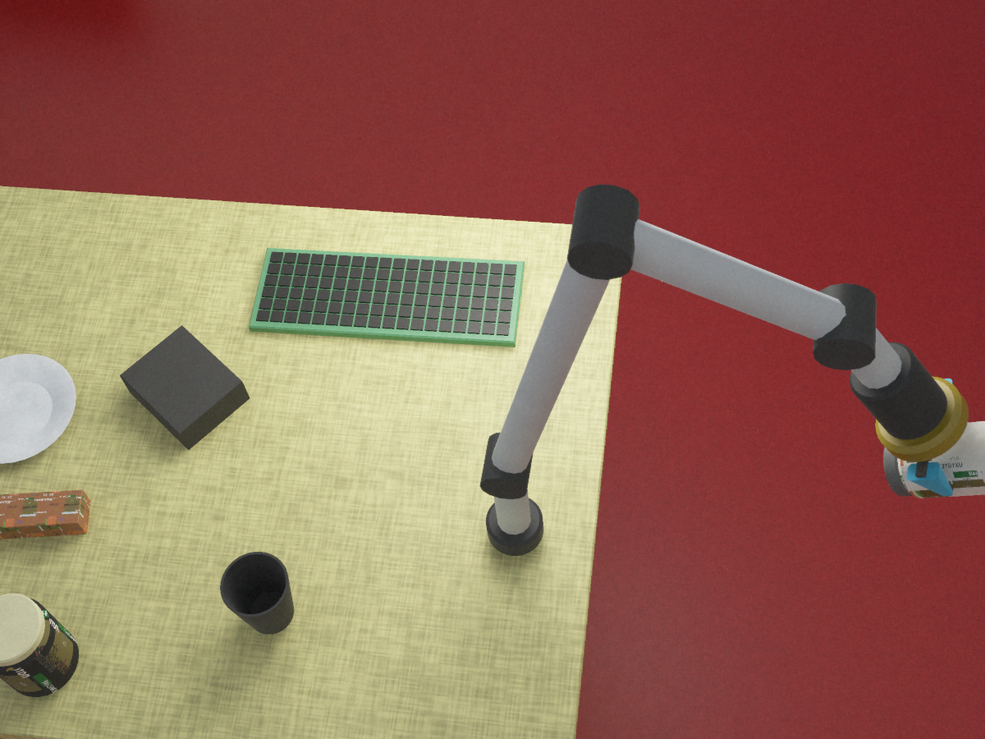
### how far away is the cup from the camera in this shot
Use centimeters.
162

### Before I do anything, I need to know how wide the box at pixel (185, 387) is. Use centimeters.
13

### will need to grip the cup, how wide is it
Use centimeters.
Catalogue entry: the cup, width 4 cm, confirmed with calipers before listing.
4

